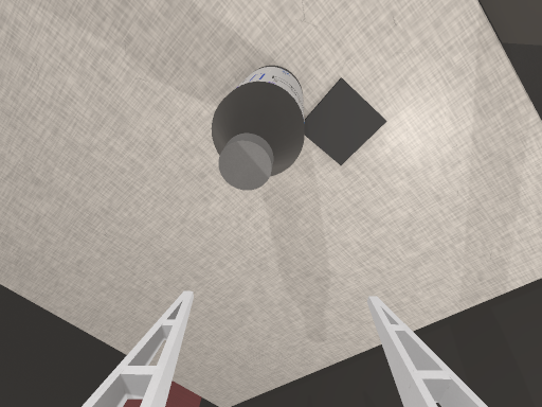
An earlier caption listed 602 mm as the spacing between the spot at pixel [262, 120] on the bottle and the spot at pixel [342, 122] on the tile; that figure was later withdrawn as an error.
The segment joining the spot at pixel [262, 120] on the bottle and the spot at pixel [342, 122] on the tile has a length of 170 mm.
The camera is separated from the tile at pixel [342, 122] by 318 mm.
